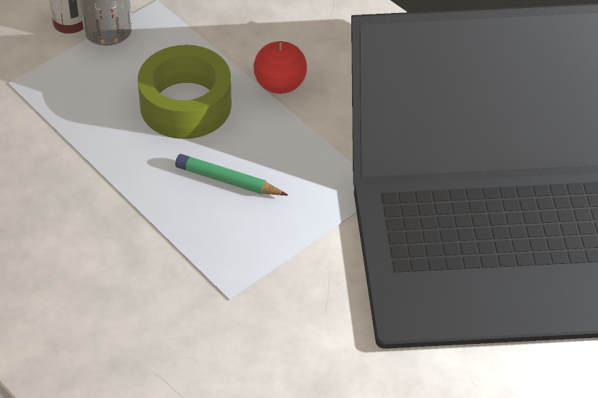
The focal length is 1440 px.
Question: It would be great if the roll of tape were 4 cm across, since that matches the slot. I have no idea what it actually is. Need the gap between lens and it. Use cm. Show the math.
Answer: Actual size ≈ 10.8 cm
Edge pixels: (139, 93), (230, 90)
Size in the image = sqrt((230 - 139)^2 + (93 - 90)^2) = 91 px
Distance = focal length * actual size / size in the image = 1440 * 10.8 / 91 = 170.9 cm
